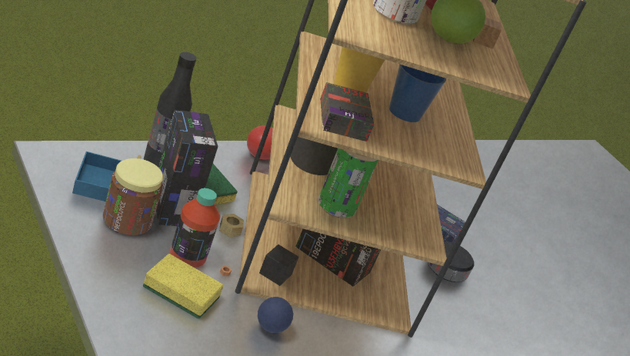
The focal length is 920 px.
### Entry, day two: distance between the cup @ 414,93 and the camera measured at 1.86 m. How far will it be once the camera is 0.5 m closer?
1.36 m

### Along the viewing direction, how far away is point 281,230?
2.15 m

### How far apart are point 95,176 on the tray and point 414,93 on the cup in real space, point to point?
0.76 m

